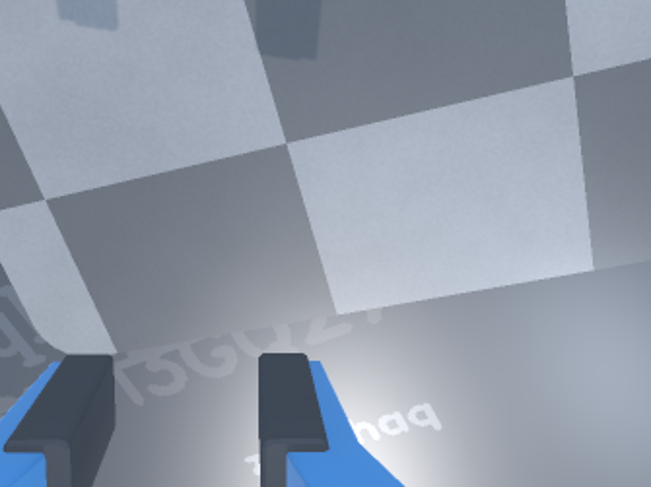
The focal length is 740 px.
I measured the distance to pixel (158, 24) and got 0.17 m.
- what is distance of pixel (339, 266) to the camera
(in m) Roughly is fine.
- about 0.21 m
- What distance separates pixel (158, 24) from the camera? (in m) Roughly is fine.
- 0.17 m
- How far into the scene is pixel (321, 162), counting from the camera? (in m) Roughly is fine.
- about 0.19 m
